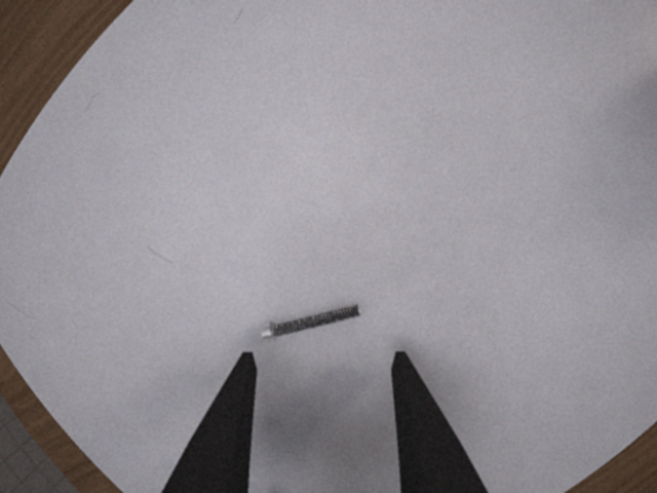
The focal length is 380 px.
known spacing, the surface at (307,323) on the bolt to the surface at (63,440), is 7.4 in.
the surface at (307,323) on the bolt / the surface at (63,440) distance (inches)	7.4
